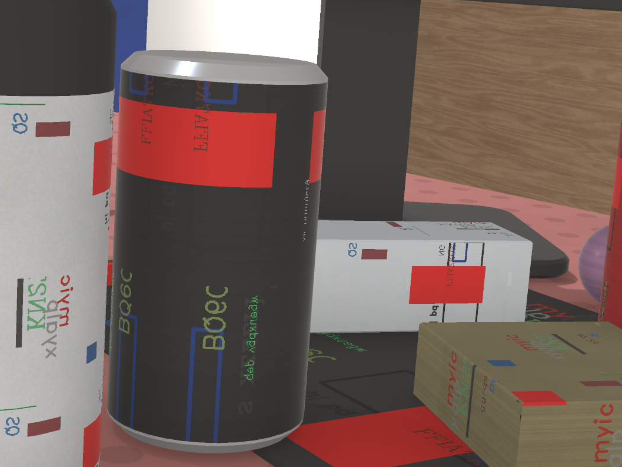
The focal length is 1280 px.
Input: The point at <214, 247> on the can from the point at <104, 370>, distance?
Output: Around 0.12 m, point to point.
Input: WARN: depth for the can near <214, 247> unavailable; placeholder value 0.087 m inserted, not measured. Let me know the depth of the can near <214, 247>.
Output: 0.387 m or so.
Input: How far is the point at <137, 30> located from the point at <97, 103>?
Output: About 1.539 m.
